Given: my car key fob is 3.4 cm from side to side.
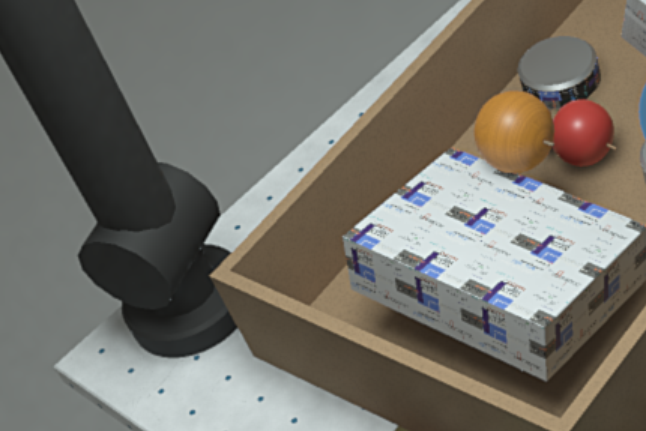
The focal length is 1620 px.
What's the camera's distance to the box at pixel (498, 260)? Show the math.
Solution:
Actual size ≈ 23.6 cm
Edge pixels: (383, 203), (613, 311)
Size in the image = √((613 − 383)² + (311 − 203)²) = 254 px
Depth = focal length × actual size / size in the image = 1620 × 23.6 / 254 = 150.5 cm
